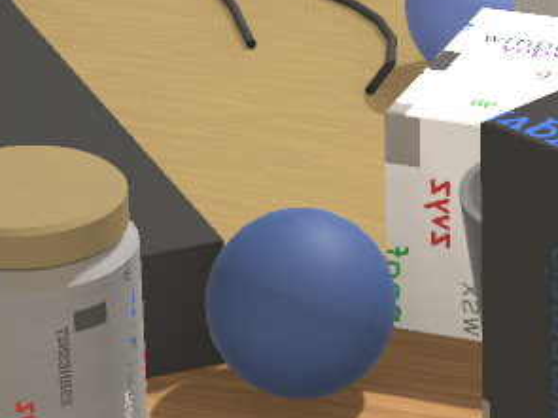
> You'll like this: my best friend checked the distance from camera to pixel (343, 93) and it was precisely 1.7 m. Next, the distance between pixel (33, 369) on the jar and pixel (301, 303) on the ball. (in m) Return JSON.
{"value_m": 0.15}
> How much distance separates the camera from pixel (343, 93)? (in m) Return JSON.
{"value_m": 1.7}
